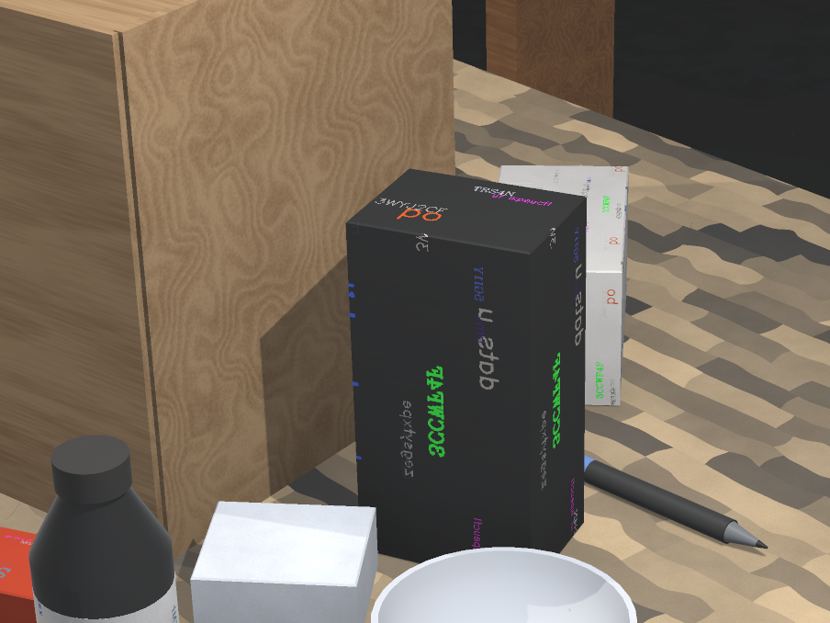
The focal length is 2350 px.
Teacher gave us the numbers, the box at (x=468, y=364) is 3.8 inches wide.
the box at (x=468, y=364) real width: 3.8 inches
